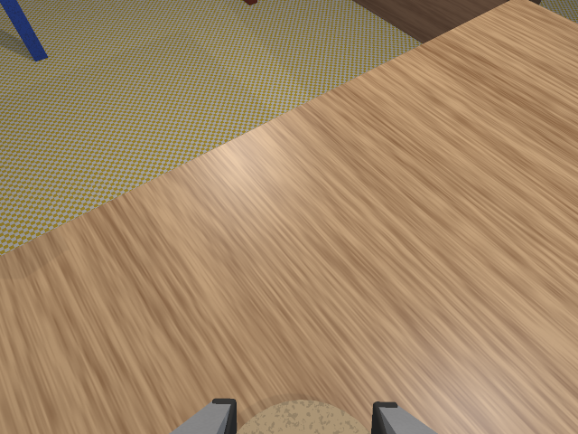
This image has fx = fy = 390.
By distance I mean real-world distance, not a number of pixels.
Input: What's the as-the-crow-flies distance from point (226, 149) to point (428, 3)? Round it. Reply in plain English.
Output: 152 cm or so.
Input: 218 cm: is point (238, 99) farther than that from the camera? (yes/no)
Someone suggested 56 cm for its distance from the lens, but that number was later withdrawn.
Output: No.
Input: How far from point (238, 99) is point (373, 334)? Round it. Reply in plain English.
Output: I get 128 cm.
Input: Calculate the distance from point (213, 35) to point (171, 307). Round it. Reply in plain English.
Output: My estimate is 162 cm.
